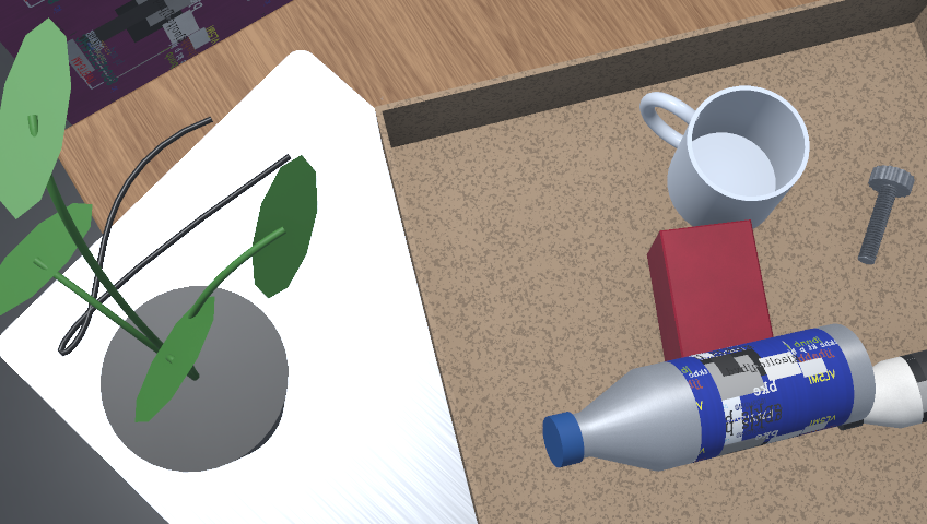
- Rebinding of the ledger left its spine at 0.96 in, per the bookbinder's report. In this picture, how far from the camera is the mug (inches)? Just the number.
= 34.4
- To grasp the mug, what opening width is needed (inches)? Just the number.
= 3.5
